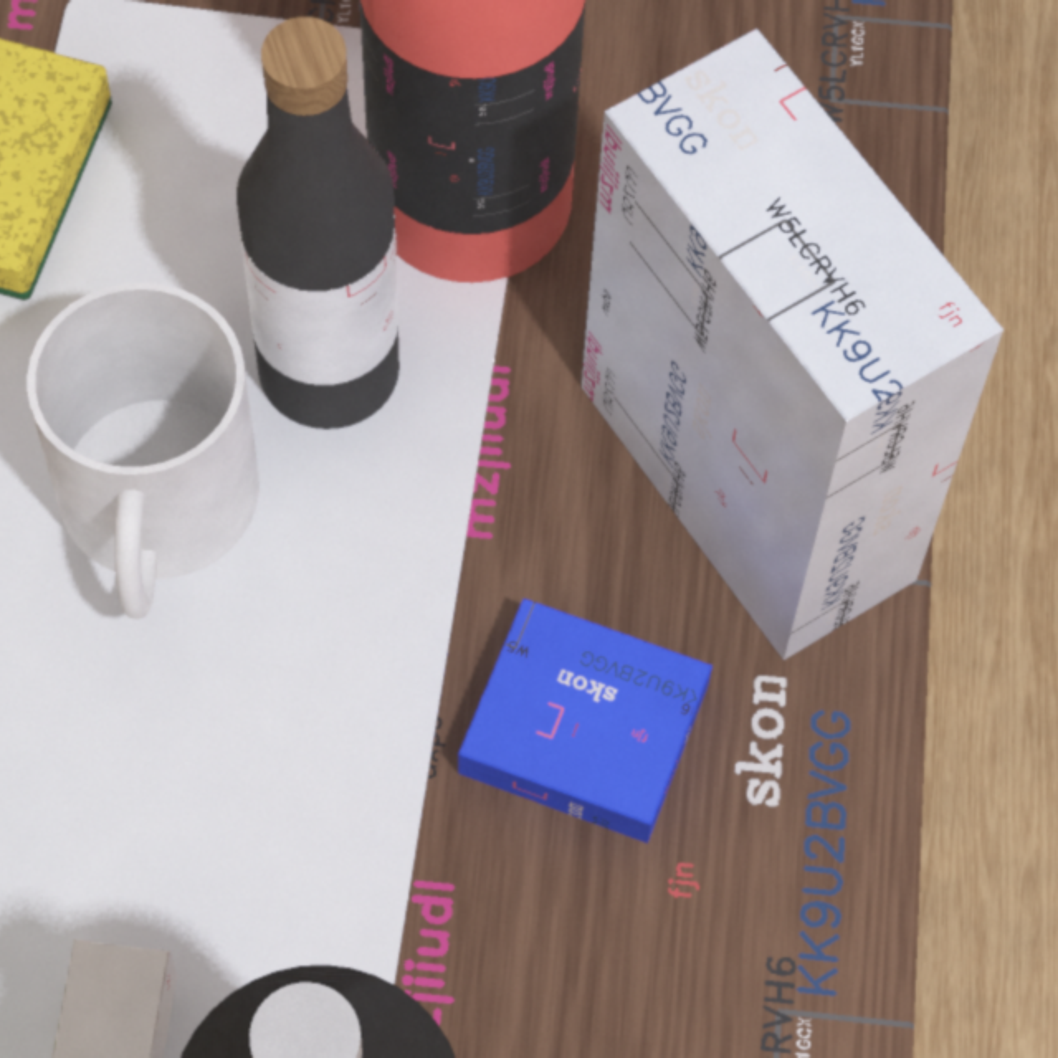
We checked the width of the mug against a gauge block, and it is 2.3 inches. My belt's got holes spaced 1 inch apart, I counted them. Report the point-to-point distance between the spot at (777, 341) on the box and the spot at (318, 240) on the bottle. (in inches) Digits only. 5.3
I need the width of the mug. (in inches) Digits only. 2.3
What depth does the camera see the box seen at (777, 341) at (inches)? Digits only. 29
